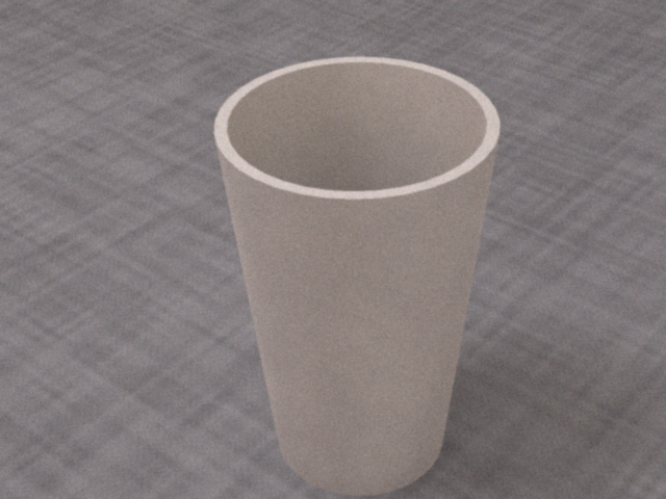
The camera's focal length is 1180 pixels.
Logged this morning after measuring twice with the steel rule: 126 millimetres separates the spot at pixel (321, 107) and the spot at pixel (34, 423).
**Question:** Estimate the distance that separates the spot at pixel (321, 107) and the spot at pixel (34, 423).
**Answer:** 126 millimetres

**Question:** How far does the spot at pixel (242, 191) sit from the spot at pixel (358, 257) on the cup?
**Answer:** approximately 30 millimetres

